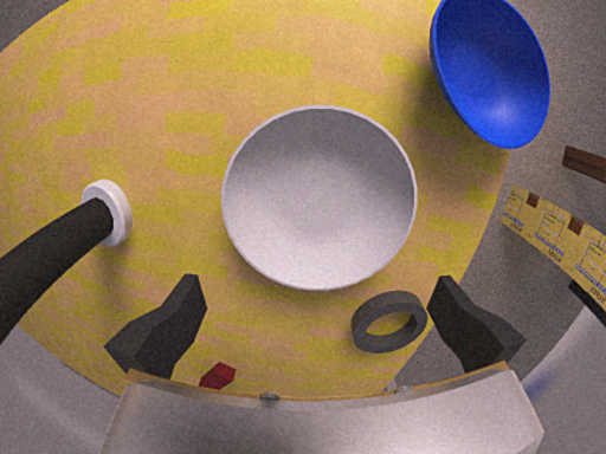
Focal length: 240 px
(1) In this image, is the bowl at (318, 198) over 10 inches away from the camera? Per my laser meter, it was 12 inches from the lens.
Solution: yes
